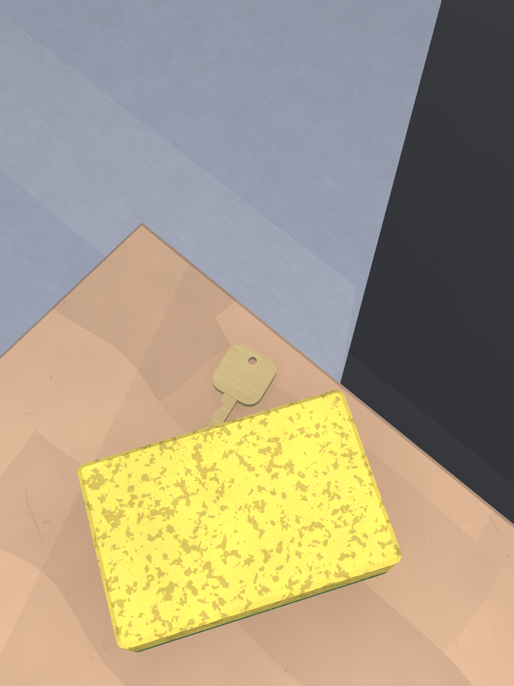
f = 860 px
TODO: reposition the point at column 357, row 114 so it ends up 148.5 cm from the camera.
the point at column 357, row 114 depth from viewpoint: 154.3 cm.
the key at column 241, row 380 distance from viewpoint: 39.5 cm.
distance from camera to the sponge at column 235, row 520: 34 cm.
